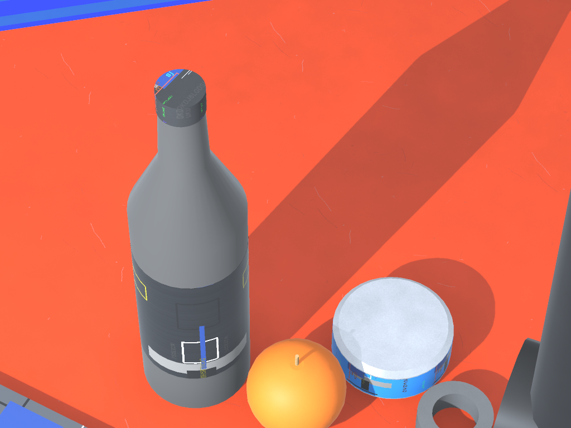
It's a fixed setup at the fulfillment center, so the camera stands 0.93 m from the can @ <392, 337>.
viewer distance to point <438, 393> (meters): 0.924
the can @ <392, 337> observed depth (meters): 0.93
